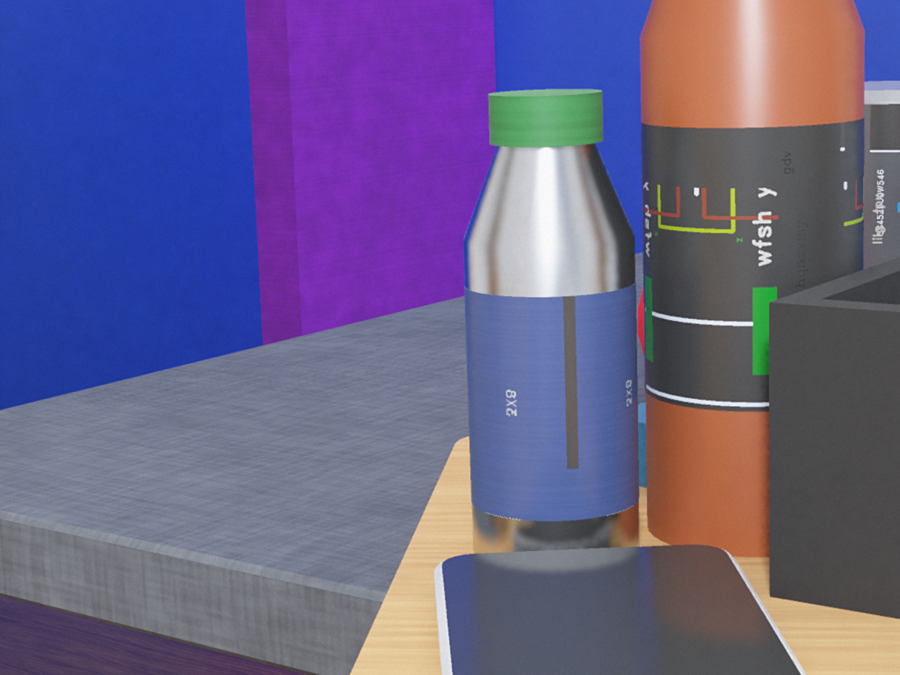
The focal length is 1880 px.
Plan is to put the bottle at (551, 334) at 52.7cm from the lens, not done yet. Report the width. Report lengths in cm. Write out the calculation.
Distance ≈ 49.7 cm
Endpoints: (465, 322), (635, 318)
Size in pixels = √((635 − 465)² + (322 − 318)²) = 170 px
True size = distance × size in pixels / focal length = 49.7 × 170 / 1880 = 4.5 cm
